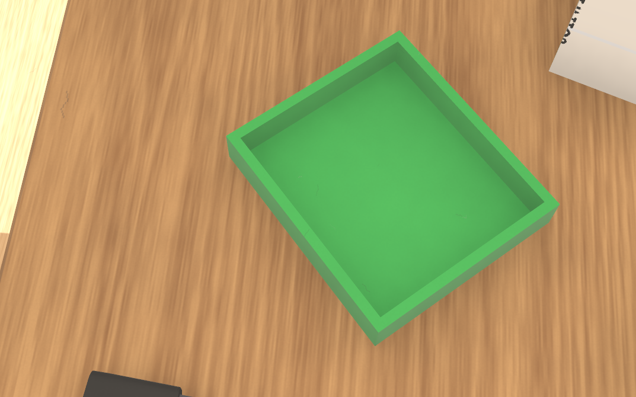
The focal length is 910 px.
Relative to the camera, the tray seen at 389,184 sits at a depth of 14.9 inches.
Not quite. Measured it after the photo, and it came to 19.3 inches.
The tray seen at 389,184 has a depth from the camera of 19.3 inches.
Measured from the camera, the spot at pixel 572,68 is 20.3 inches away.
